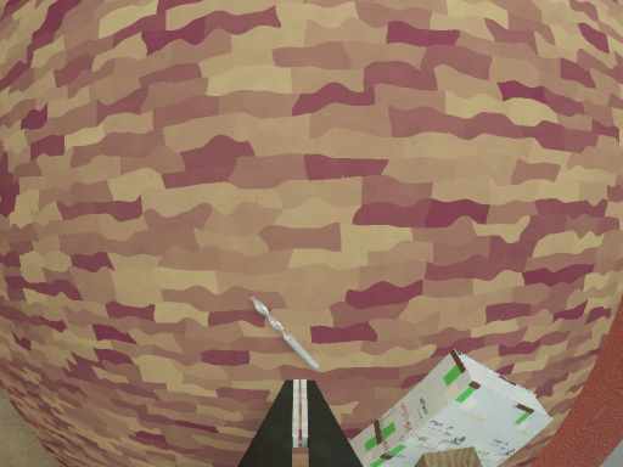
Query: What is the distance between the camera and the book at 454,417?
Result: around 15.8 cm
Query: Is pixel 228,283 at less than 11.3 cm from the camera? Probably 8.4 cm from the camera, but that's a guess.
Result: no
